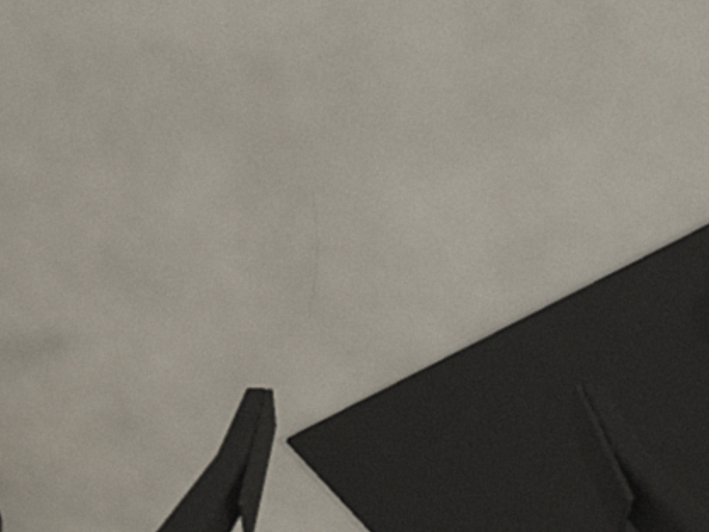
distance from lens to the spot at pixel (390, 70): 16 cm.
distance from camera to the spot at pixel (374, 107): 16.6 cm
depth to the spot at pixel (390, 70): 16 cm
